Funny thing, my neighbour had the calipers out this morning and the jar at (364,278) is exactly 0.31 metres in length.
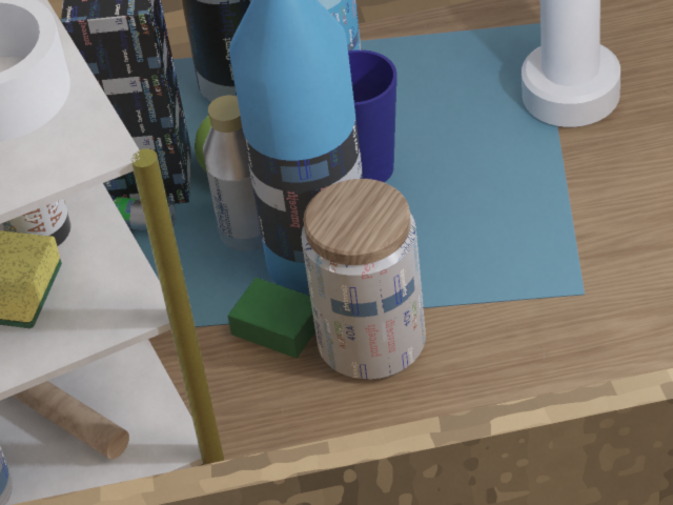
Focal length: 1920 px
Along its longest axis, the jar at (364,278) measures 0.31 metres.
